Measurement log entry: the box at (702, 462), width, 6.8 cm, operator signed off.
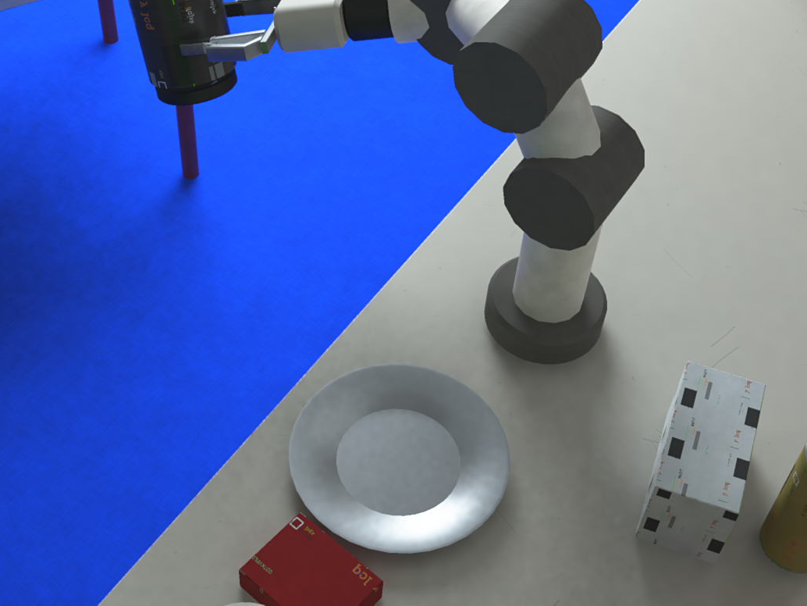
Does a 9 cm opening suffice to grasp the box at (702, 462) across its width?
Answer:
Yes
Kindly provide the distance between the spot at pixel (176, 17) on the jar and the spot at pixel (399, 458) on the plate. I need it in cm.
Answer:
44 cm
